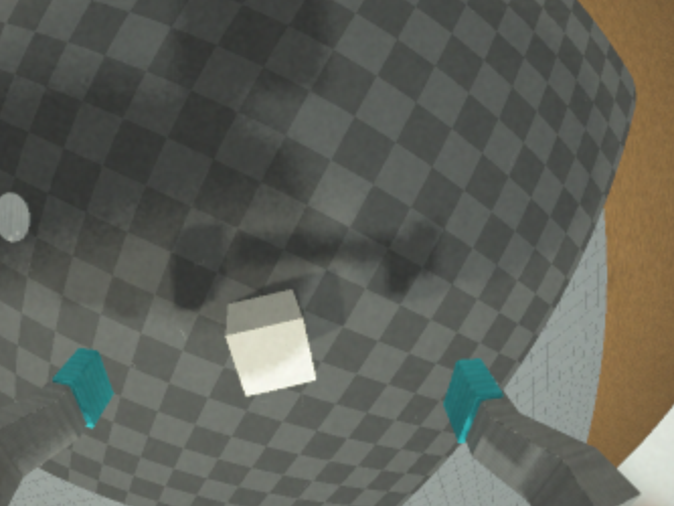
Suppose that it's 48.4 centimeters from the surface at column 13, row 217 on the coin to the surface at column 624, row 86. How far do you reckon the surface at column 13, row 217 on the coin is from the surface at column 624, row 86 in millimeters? Straight line: 484 millimeters.
